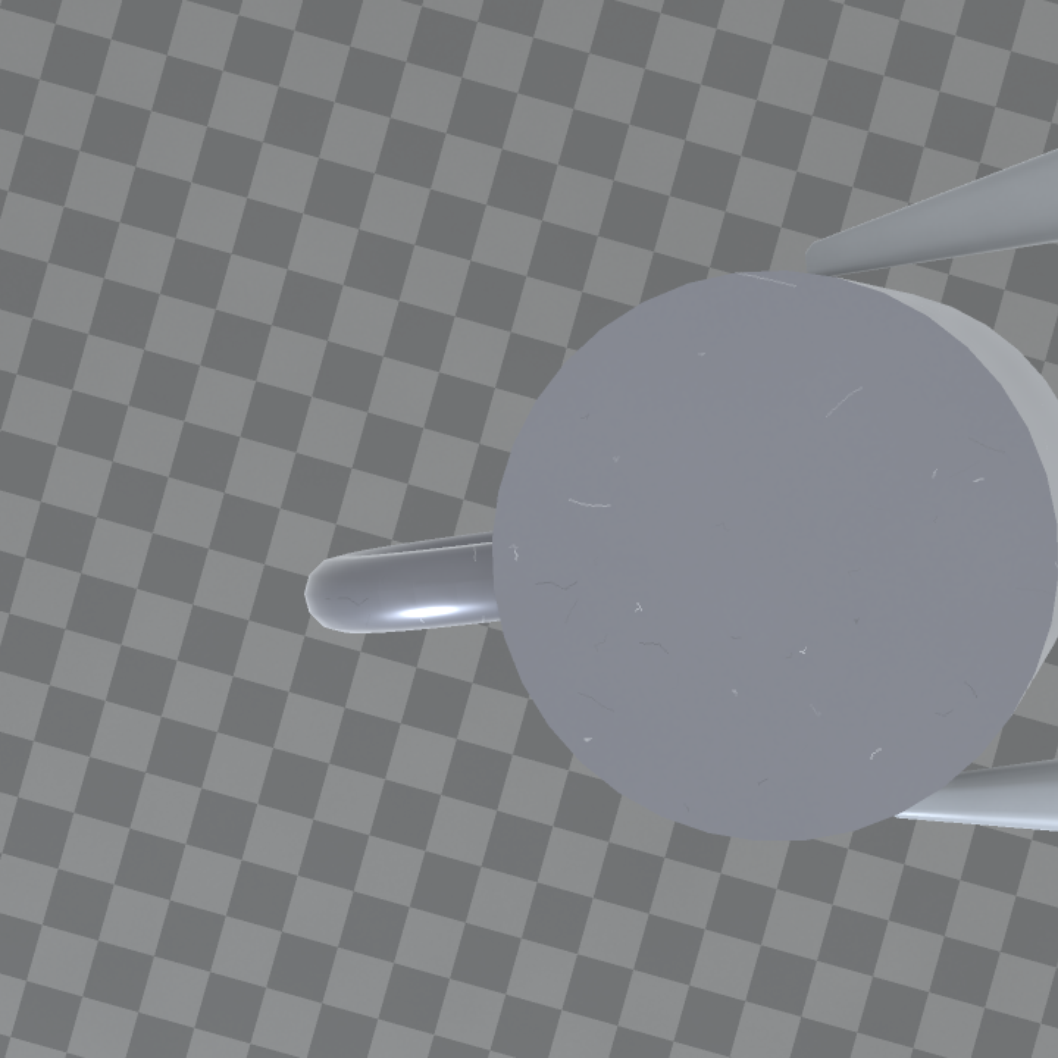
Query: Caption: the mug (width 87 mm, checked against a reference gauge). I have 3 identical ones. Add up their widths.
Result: 261 mm
